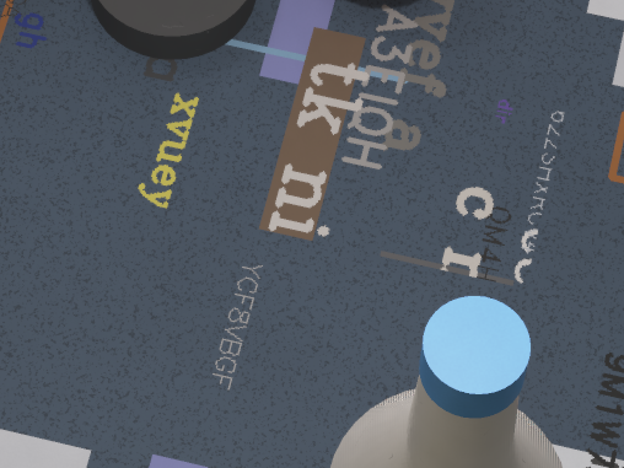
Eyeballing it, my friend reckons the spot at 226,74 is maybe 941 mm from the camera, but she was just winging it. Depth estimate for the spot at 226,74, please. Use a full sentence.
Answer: The distance between the lens and the spot at 226,74 is 1194 mm.
